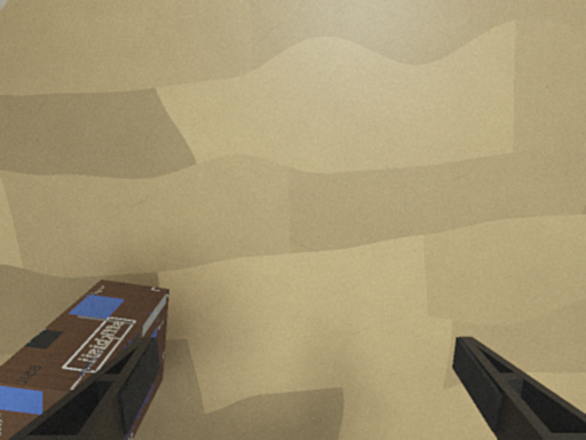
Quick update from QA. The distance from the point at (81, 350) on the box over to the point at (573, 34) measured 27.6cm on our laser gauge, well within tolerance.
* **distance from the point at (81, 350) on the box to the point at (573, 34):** 27.6cm
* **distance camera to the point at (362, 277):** 23.8cm
